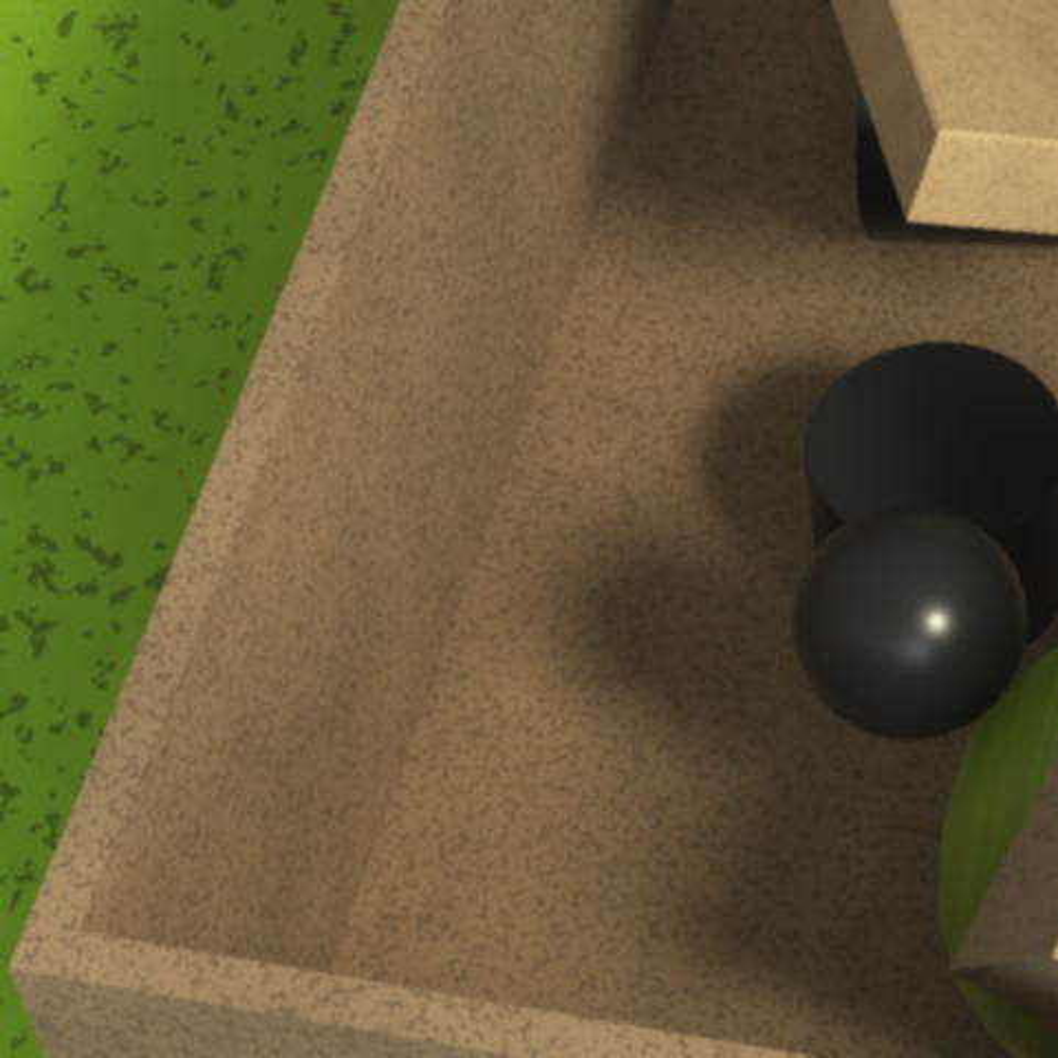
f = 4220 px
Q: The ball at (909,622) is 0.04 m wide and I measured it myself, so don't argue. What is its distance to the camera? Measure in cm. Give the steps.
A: Actual span ≈ 4.0 cm (your figure)
Endpoints: (792, 622), (1026, 622)
Span in pixels = 1026 − 792 = 234 px
Depth = focal length × actual span ÷ span in pixels = 4220 × 4.0 ÷ 234 = 72.1 cm
